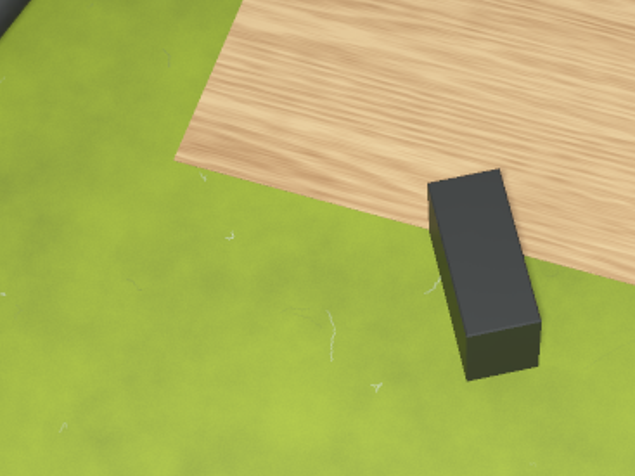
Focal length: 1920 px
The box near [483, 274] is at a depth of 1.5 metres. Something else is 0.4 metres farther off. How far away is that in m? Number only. 1.9
